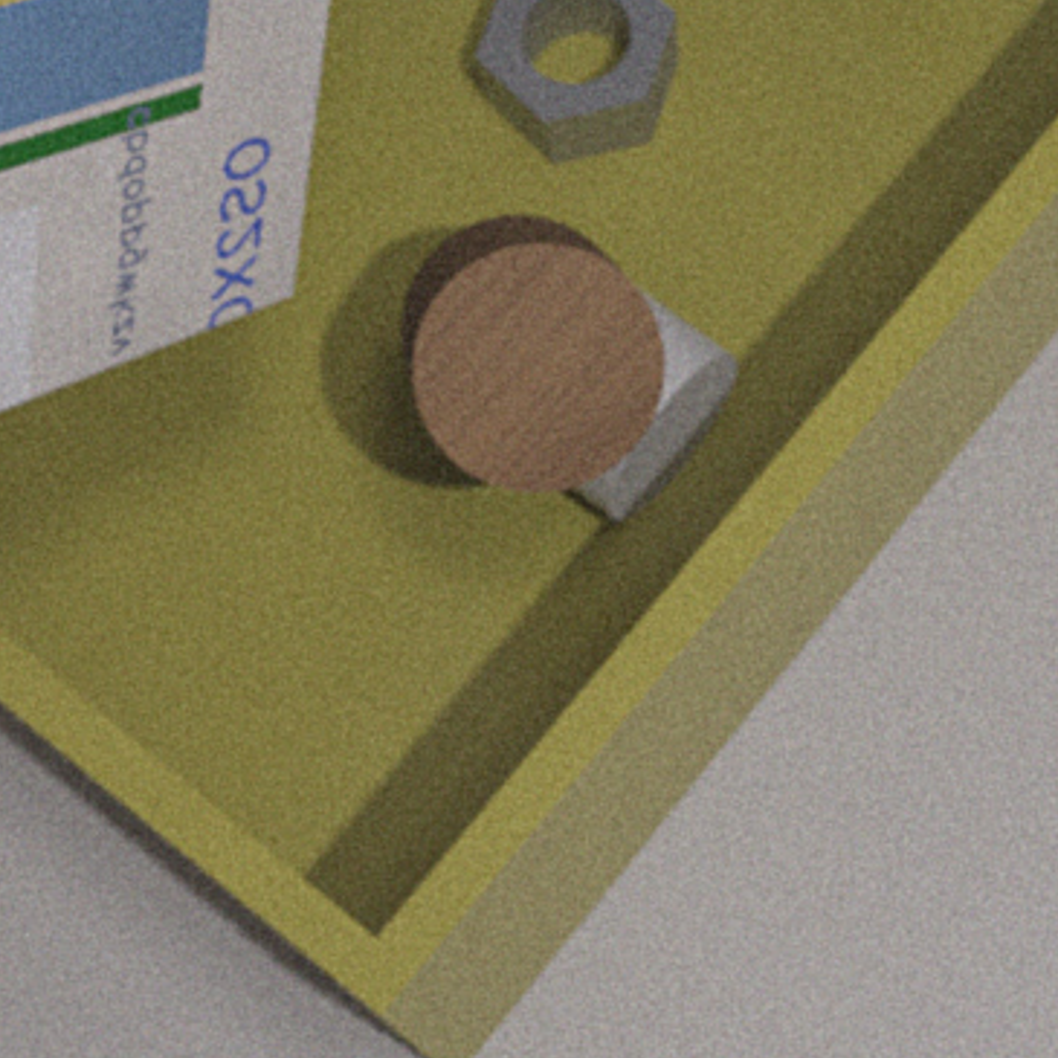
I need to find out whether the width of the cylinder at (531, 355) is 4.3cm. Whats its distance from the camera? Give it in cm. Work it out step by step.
Real size ≈ 4.3 cm
Opposite edges: (430, 257), (627, 454)
Apparent size = √((627 − 430)² + (454 − 257)²) = 279 px
Focal length ≈ 2490 px
Depth = focal length × real size / apparent size = 2490 × 4.3 / 279 = 38.4 cm
